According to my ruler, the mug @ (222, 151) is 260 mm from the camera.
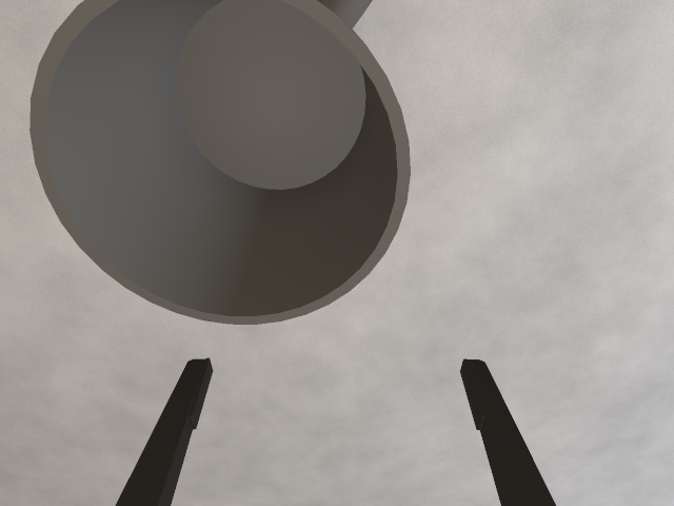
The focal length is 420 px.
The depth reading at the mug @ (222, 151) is 260 mm.
